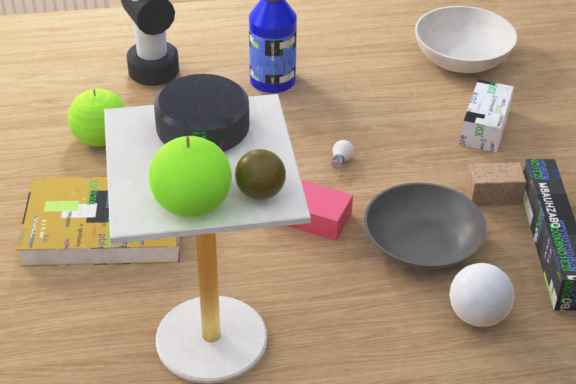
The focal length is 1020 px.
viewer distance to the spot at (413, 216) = 120cm
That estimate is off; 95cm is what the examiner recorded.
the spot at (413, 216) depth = 95cm
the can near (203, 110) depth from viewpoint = 71cm
